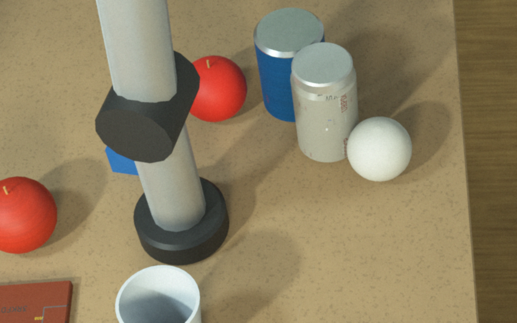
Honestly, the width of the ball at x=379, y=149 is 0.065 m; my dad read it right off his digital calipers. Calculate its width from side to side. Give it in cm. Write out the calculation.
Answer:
True size = 6.5 cm (as stated)
There's nothing to calculate: the width is 6.5 cm.
